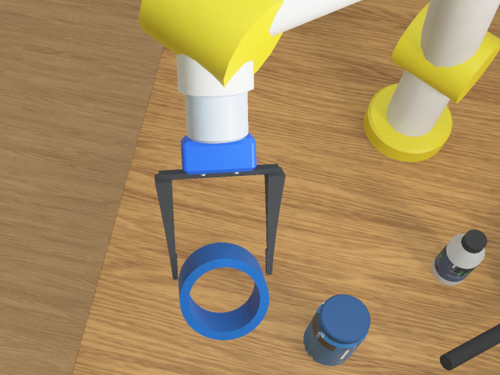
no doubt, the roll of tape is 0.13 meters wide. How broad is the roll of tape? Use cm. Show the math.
Physical size ≈ 13.0 cm (given)
There's nothing to calculate: the width is 13.0 cm.
